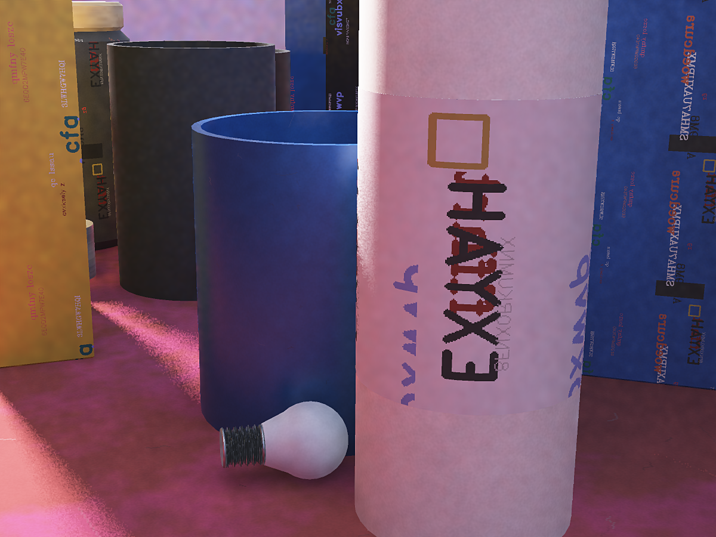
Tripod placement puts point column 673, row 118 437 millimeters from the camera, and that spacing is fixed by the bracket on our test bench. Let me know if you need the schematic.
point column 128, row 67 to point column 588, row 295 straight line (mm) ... 286
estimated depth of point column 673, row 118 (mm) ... 437
